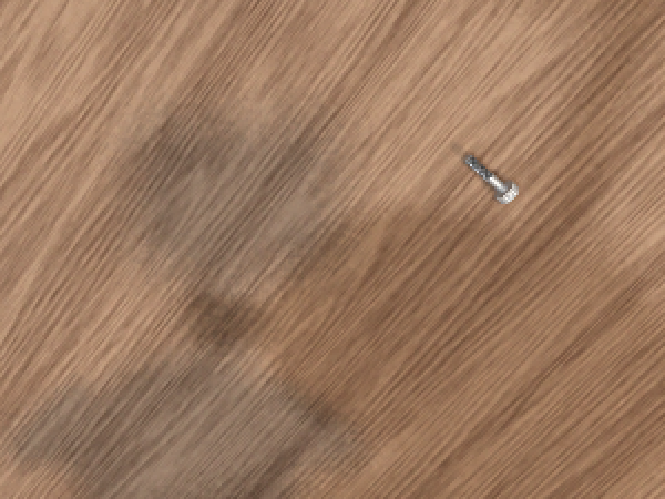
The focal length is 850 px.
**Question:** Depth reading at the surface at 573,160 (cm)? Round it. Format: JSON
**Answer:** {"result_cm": 28}

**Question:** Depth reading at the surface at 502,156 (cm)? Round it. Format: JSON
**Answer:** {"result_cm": 28}

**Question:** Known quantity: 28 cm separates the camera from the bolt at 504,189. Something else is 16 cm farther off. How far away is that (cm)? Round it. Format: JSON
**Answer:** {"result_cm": 44}

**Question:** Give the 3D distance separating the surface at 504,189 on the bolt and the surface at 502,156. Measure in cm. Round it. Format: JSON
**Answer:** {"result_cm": 1}

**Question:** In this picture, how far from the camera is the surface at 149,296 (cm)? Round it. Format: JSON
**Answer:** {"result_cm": 28}

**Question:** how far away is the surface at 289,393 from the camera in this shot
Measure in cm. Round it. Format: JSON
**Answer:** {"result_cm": 30}

